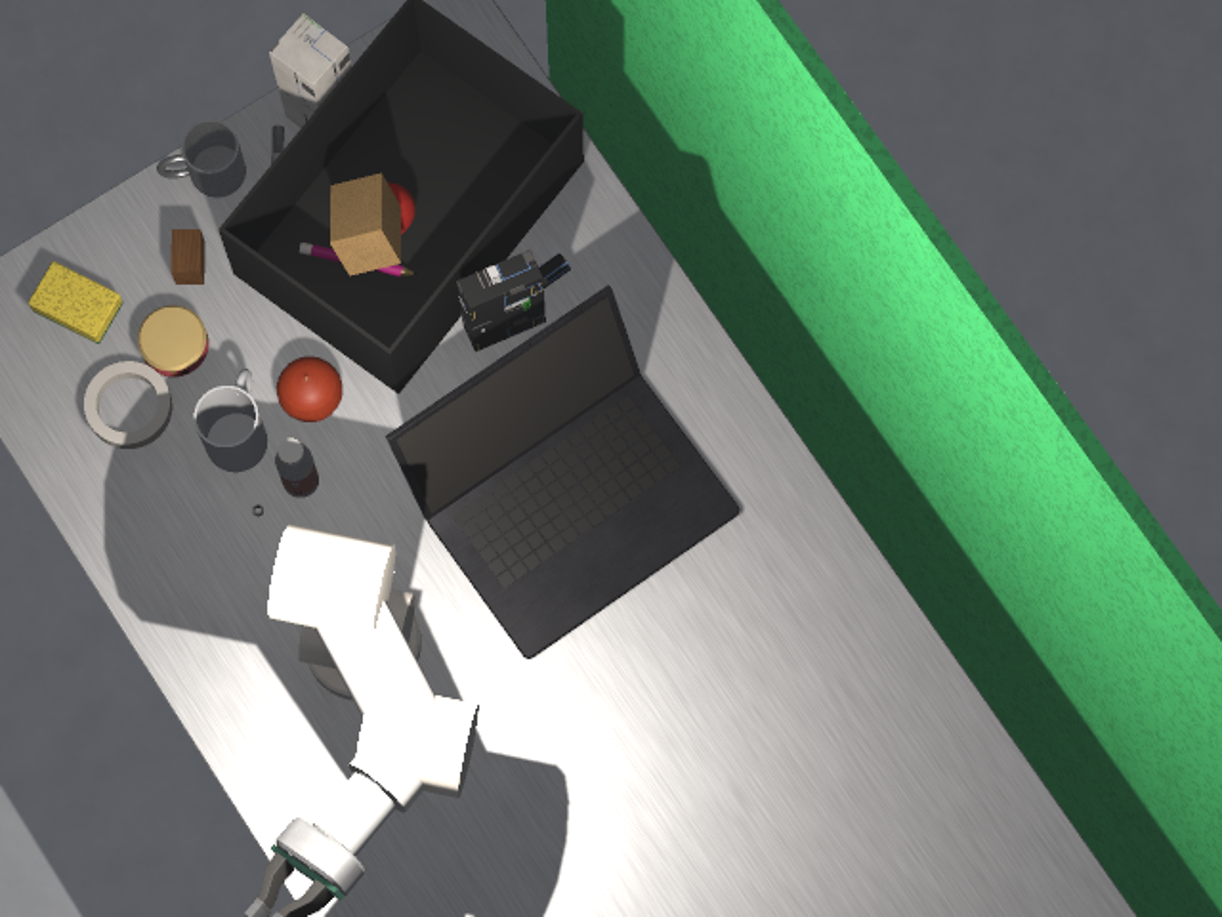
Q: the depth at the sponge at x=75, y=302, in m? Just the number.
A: 4.08
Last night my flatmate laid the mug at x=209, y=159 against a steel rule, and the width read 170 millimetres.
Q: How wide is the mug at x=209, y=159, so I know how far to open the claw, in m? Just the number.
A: 0.17
